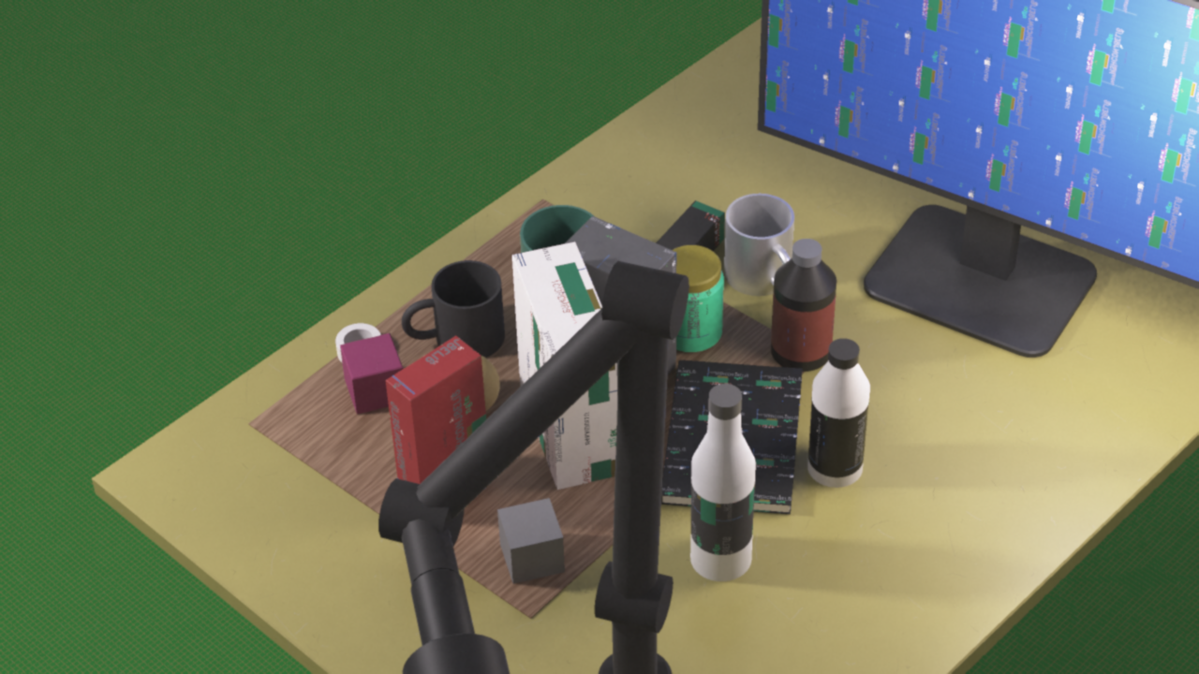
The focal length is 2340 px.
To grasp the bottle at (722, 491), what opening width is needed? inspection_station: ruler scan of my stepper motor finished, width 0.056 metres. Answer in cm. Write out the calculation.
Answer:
Depth ≈ 219.1 cm
Endpoints: (691, 482), (754, 483)
Span in pixels = sqrt((754 - 691)^2 + (483 - 482)^2) = 63 px
Actual span = depth * span in pixels / focal length = 219.1 * 63 / 2340 = 5.9 cm
